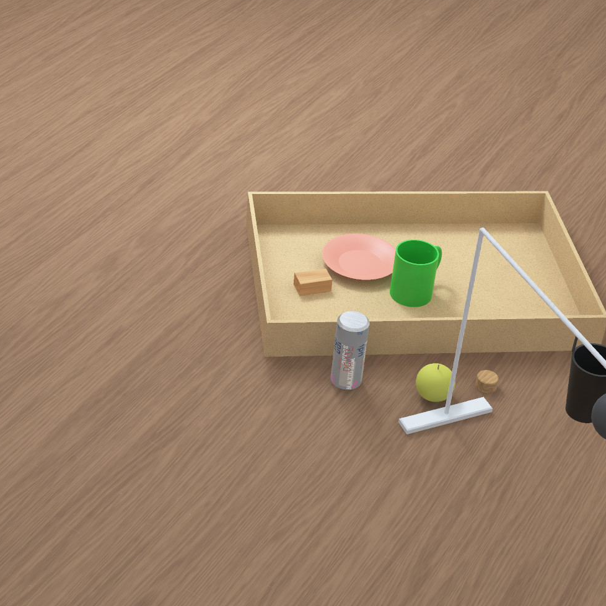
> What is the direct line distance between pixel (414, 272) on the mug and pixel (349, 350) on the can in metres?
0.27
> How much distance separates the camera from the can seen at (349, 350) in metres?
2.06
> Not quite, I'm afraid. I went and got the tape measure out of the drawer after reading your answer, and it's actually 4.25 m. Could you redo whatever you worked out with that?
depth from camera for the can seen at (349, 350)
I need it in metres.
4.25
